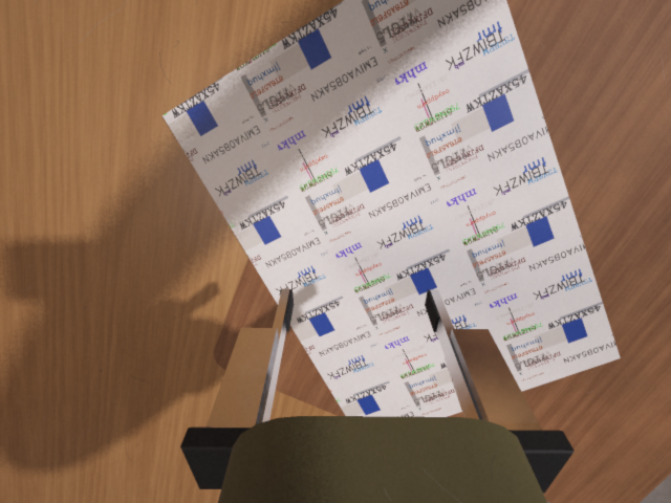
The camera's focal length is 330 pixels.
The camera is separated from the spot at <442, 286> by 23.5 cm.
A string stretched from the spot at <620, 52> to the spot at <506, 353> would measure 20.2 cm.
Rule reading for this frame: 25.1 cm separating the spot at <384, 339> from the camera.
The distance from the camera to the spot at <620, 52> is 18.6 cm.
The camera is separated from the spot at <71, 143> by 22.2 cm.
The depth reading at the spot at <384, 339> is 25.1 cm.
